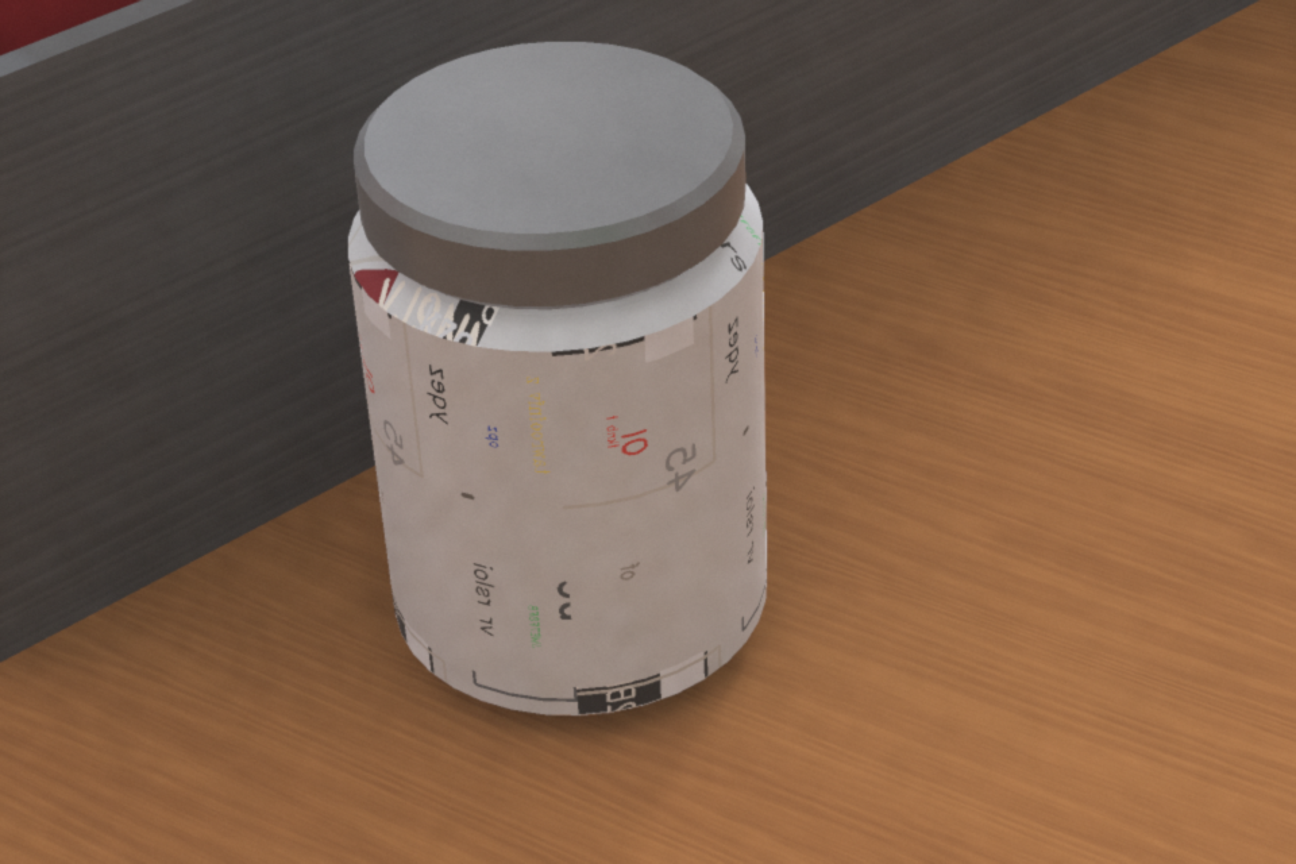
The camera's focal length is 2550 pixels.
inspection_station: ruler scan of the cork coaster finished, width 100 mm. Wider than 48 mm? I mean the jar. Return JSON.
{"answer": true}
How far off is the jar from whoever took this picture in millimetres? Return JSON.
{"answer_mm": 424}
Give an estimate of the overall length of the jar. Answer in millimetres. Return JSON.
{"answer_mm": 123}
